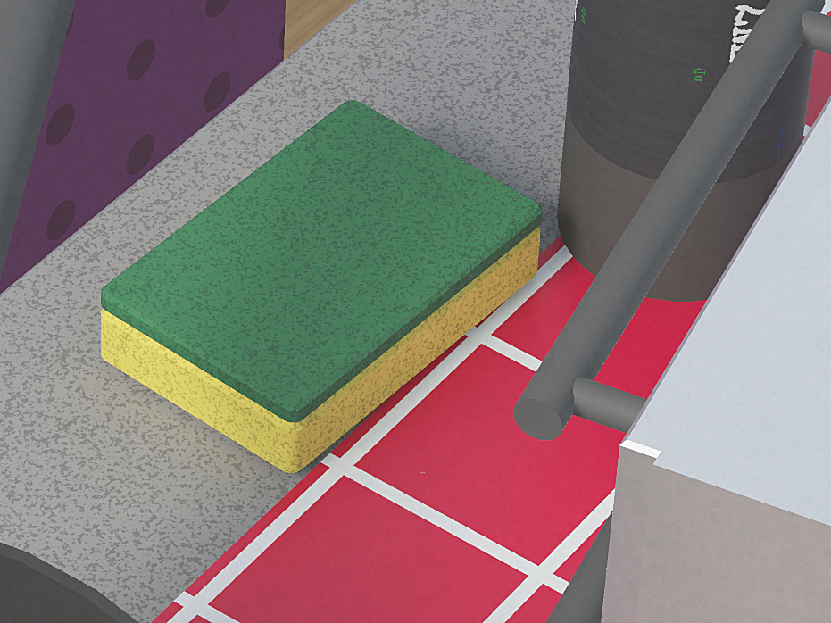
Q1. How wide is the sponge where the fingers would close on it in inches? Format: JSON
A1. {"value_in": 2.7}

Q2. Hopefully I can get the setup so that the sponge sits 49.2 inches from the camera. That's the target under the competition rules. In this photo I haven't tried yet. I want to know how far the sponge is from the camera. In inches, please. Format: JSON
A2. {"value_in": 45.7}

